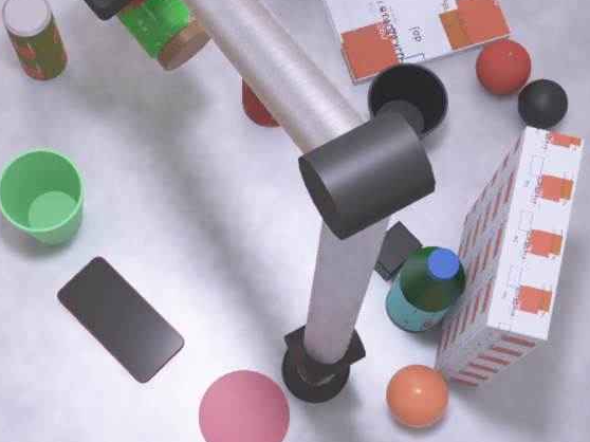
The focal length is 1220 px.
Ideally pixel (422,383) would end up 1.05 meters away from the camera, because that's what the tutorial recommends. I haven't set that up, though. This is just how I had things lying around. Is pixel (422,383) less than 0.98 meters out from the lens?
No.
